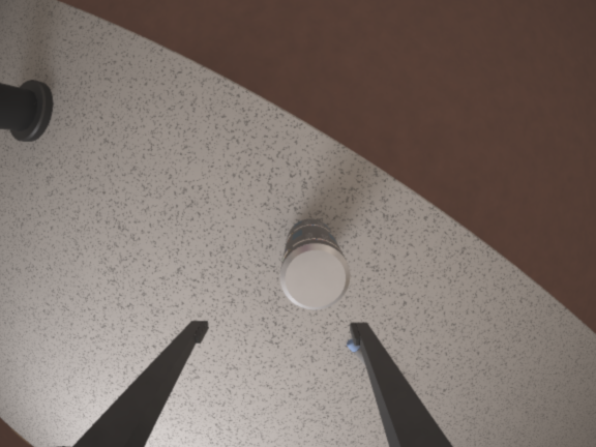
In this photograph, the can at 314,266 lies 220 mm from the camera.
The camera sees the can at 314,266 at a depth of 220 mm.
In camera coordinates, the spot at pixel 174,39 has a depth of 1021 mm.
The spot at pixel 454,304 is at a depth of 358 mm.
